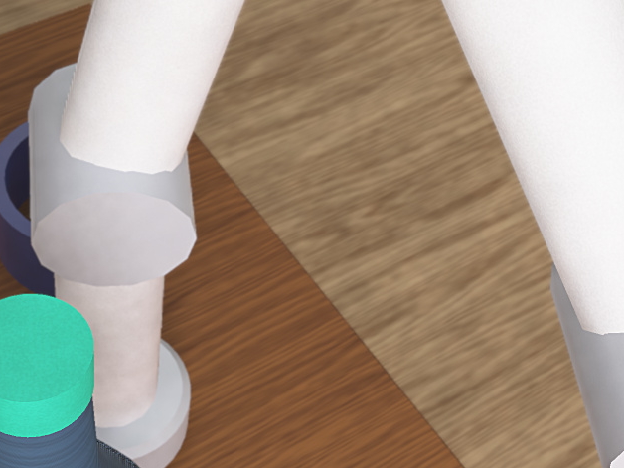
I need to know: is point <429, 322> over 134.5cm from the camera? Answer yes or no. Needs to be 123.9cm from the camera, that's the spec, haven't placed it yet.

yes

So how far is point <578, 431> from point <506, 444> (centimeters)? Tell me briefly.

Around 10.1cm.

